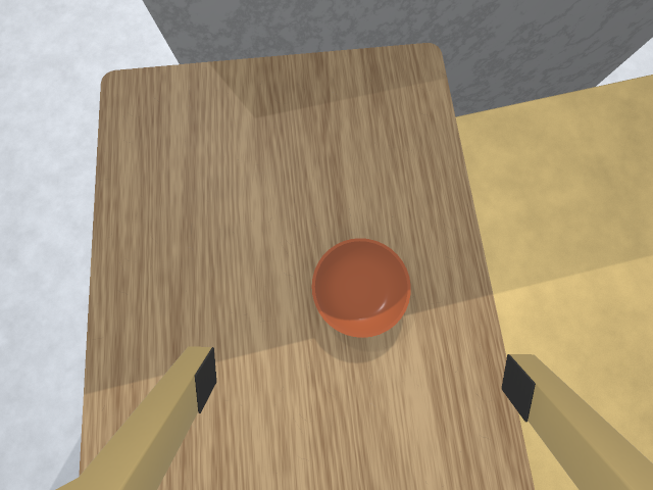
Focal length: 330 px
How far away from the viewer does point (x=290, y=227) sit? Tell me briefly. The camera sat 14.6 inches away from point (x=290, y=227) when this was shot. Depth: 14.6 inches.
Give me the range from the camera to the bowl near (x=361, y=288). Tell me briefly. 13.8 inches from the camera.
